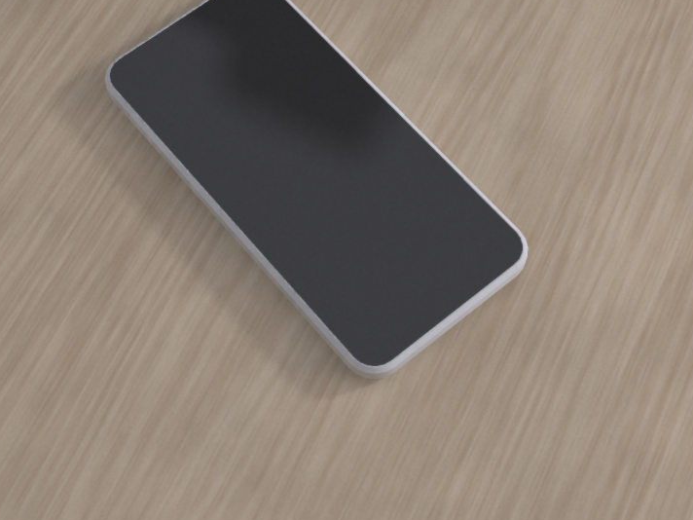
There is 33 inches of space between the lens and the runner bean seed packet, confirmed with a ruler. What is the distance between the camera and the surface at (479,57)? The distance between the lens and the surface at (479,57) is 19.1 inches.
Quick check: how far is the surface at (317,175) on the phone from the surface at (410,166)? The segment joining the surface at (317,175) on the phone and the surface at (410,166) has a length of 1.3 inches.
